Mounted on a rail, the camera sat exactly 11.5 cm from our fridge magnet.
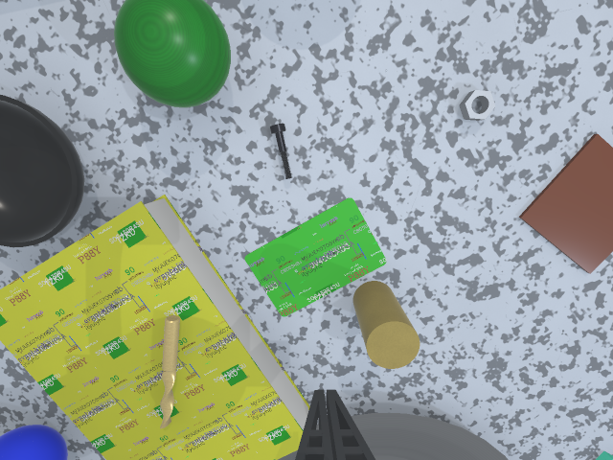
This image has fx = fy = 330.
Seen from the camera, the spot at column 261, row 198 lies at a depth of 22 cm.
